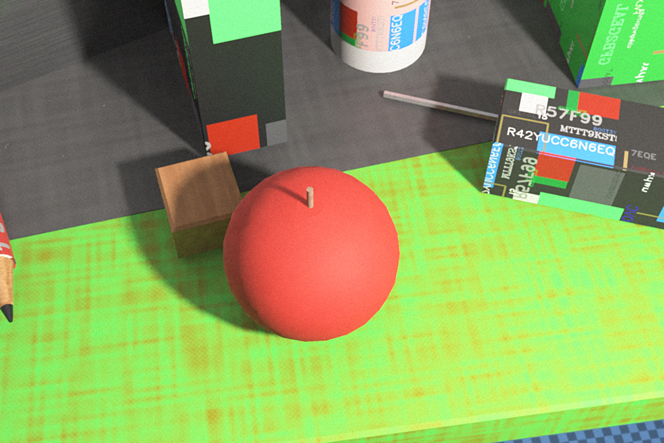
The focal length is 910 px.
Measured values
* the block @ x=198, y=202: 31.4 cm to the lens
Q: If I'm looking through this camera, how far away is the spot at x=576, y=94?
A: 33 cm
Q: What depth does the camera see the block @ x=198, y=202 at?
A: 31.4 cm
